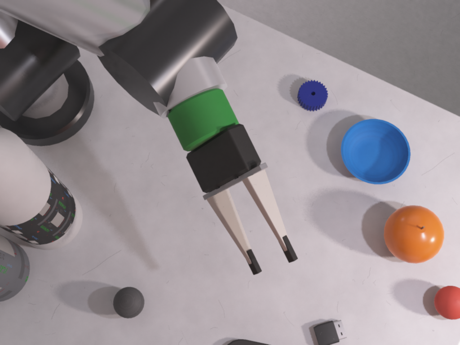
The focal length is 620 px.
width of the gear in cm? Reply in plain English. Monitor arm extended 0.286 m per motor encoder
Probably around 4.2 cm.

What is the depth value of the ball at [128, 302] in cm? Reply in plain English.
Its depth is about 77.3 cm.

